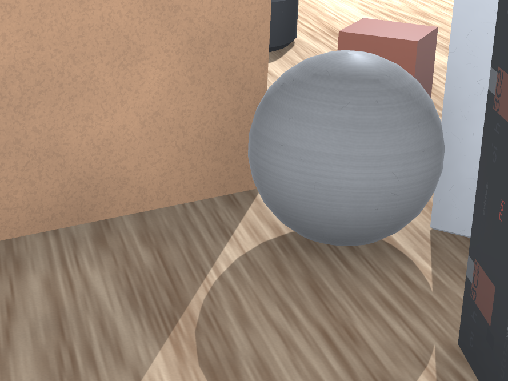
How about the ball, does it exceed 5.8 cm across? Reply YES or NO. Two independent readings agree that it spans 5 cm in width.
NO
